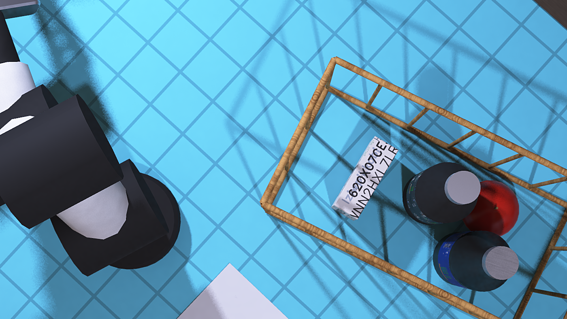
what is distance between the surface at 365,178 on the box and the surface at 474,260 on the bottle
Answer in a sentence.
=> I get 6.6 inches.
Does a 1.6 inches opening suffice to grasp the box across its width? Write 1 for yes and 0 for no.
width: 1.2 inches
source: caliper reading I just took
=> 1
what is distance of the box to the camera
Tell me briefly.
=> 43.9 inches from the camera.
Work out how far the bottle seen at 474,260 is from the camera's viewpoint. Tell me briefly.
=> 39.3 inches from the camera.
